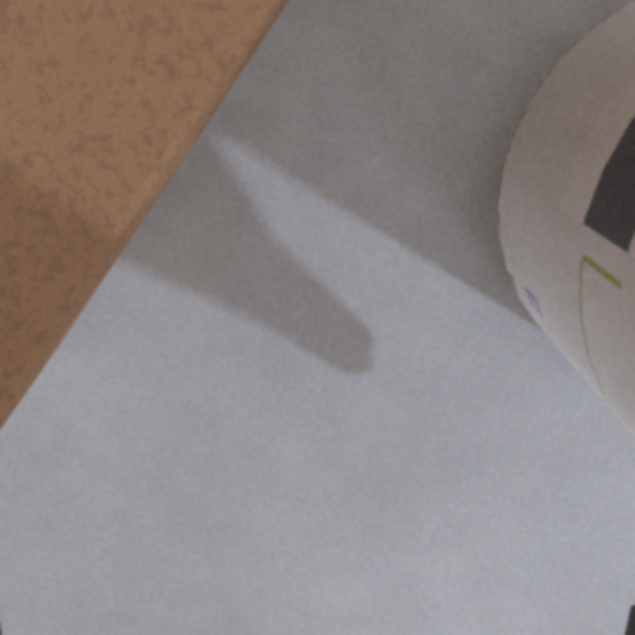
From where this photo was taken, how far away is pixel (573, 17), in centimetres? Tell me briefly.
13.5 centimeters.

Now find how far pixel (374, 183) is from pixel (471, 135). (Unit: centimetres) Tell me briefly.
About 1.9 centimeters.

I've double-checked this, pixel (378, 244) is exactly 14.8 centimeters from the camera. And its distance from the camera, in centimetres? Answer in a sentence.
The answer is 14.8 centimeters.

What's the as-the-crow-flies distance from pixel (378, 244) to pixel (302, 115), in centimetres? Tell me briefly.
2.9 centimeters

